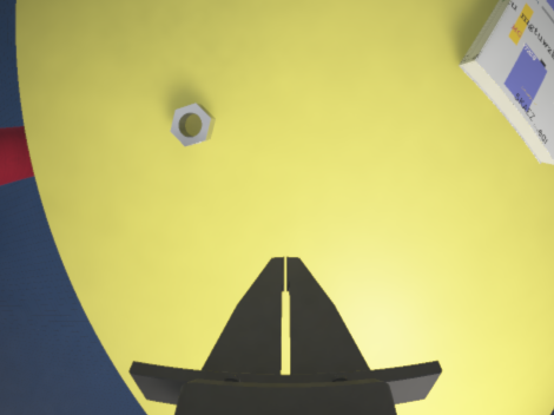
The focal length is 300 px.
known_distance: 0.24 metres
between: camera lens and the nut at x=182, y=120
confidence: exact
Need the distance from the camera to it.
The answer is 0.24 metres.
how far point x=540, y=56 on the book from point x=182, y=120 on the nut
Straight line: 0.346 metres.
